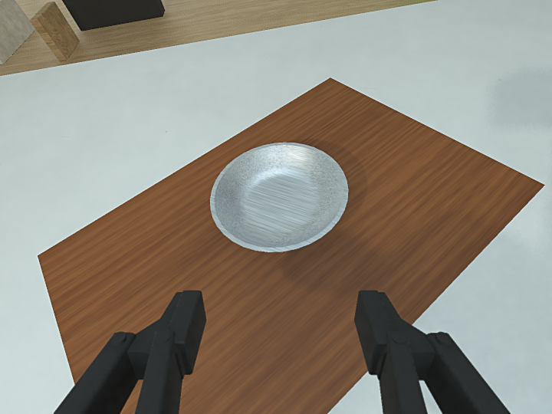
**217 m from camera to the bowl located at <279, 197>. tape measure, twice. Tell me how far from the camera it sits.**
That 217 m doesn't fit this picture. I'd estimate 217 mm.

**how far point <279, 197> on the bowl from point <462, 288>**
127 mm

